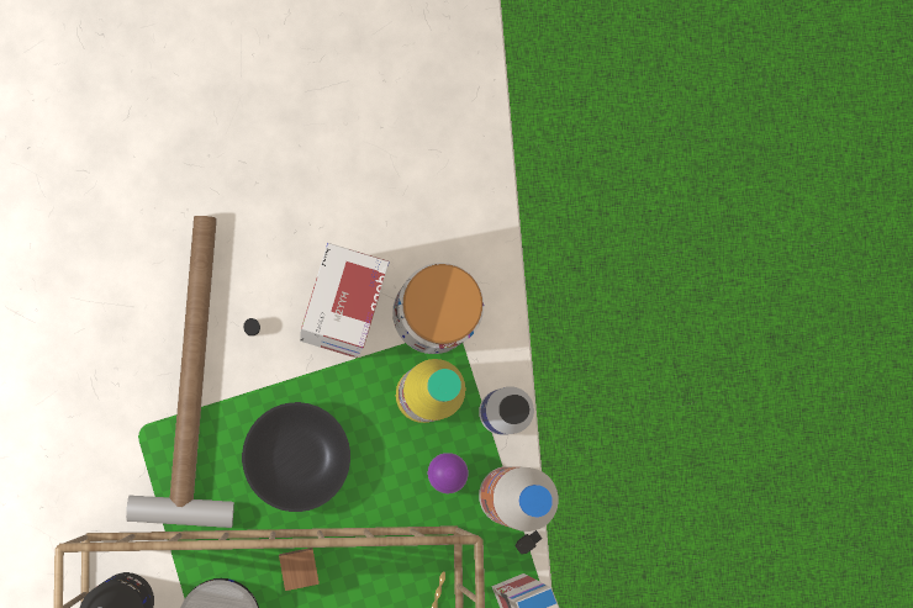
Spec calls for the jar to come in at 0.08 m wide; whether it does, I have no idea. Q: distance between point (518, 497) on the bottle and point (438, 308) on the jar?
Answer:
around 0.21 m
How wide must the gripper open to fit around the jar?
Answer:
around 0.1 m
